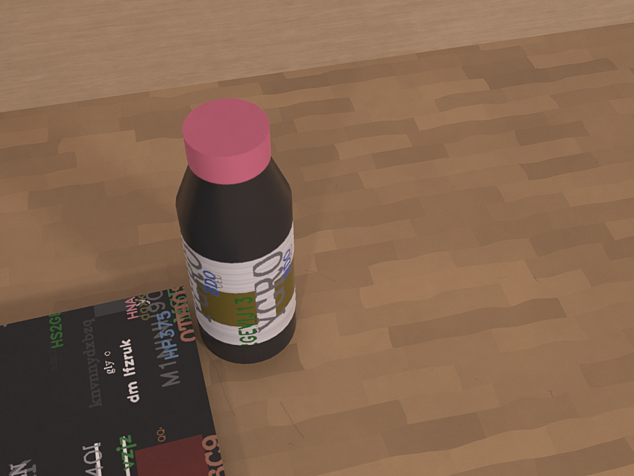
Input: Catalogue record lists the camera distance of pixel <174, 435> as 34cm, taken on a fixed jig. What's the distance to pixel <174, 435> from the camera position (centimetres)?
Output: 34cm
